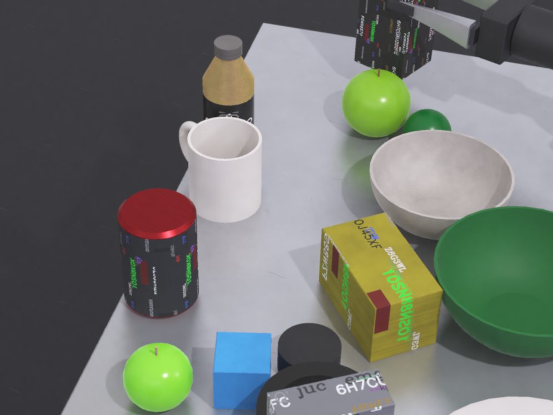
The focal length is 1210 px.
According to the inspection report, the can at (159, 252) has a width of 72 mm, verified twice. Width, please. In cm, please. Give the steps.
Real span = 7.2 cm (your figure)
Answer: 7.2 cm
